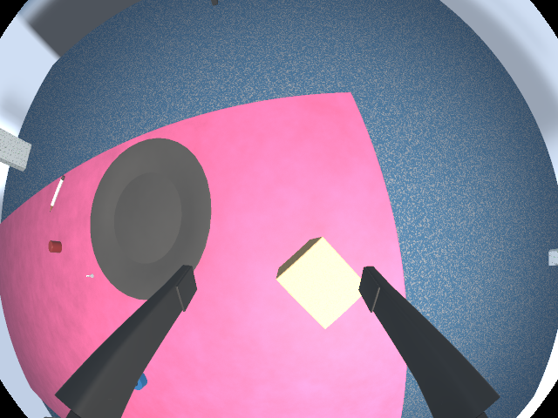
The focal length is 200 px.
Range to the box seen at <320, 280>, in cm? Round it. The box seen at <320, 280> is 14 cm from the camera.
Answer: 14 cm
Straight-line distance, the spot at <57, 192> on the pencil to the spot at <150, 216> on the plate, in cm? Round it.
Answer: 30 cm
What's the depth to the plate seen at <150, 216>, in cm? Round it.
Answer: 23 cm
